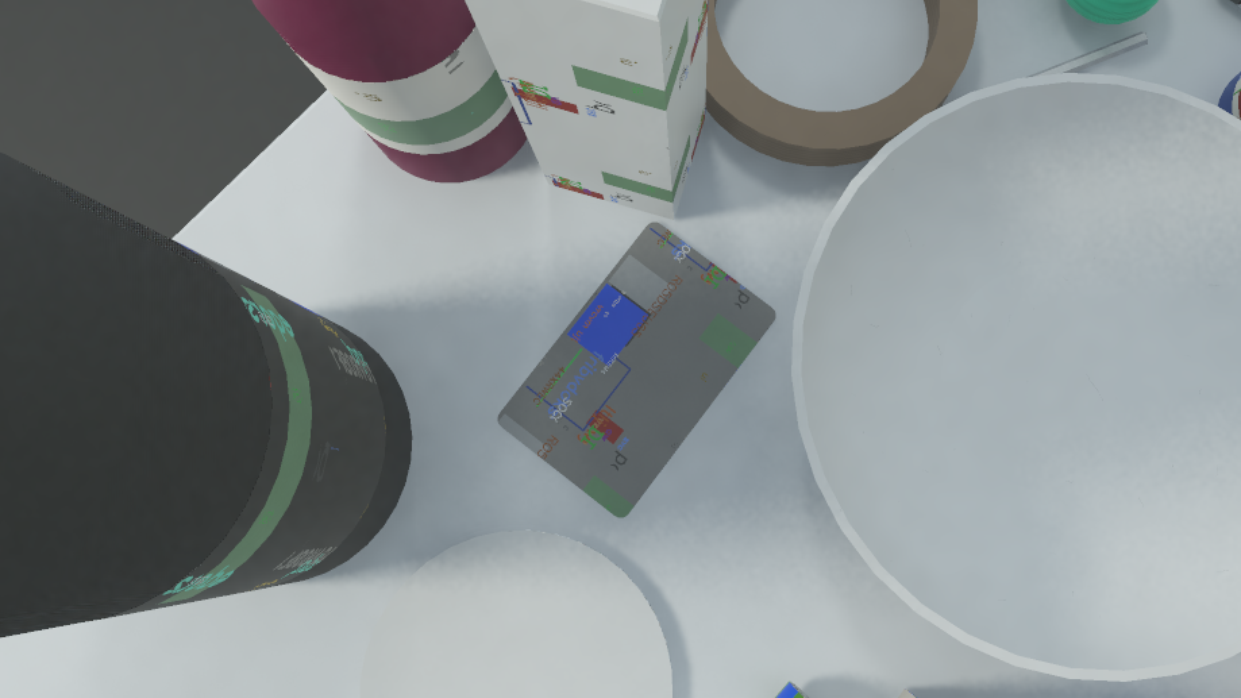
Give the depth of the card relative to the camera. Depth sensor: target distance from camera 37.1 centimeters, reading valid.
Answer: 37.1 centimeters
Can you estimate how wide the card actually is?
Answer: about 4.3 centimeters
